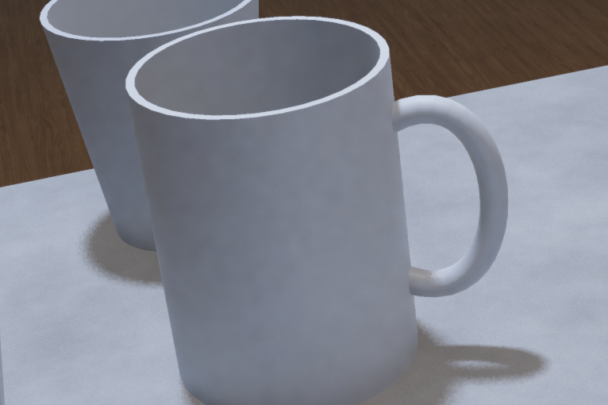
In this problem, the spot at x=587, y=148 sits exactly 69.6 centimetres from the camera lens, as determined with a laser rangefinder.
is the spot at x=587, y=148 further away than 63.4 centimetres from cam Yes.
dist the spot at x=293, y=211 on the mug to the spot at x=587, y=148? 24.9 centimetres.
